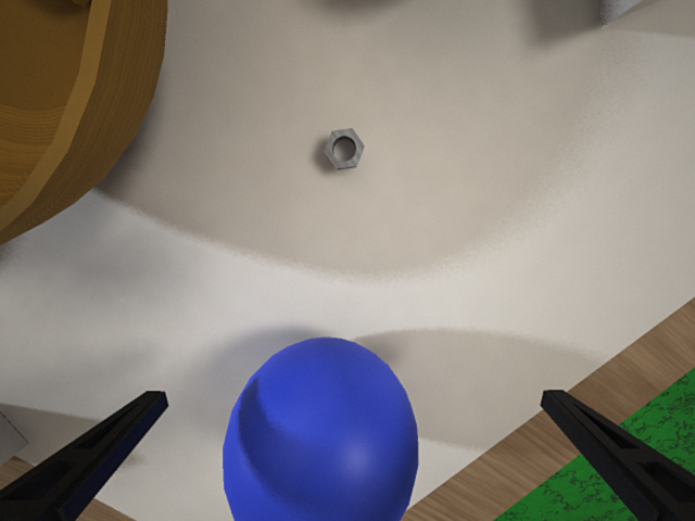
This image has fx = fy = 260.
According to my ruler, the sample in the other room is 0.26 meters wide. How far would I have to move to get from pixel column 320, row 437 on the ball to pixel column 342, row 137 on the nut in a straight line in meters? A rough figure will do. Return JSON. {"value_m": 0.09}
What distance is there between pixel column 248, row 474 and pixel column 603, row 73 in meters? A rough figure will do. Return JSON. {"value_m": 0.17}
